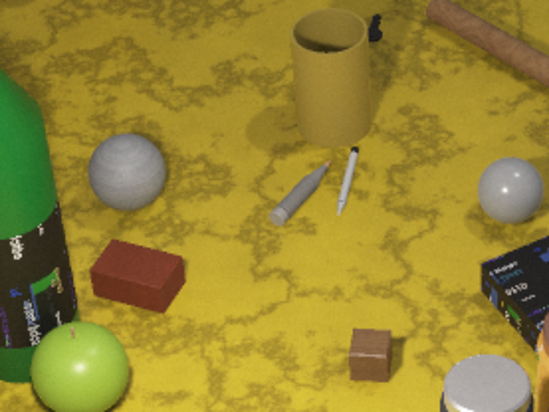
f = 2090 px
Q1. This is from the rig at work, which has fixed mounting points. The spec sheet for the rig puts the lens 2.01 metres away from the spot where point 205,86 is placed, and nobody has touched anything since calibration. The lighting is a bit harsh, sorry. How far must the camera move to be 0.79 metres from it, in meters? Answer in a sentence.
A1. Going by the figure you gave, it's 1.22 metres.

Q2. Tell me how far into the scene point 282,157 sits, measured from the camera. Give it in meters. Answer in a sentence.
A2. The depth is 1.92 metres.

